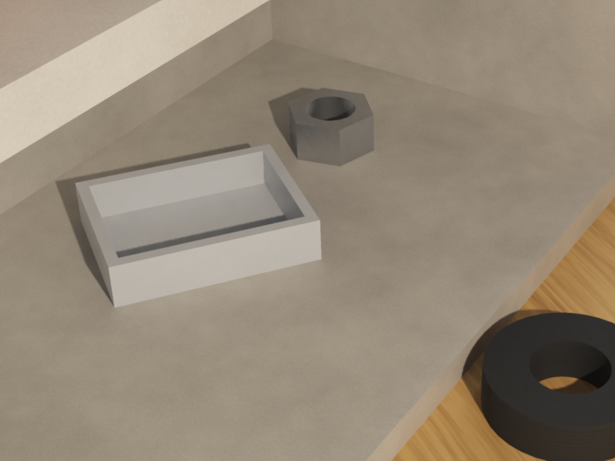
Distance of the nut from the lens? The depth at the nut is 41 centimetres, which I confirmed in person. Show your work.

Depth ≈ 41.0 cm (from the question)
So the depth is 41.0 cm.
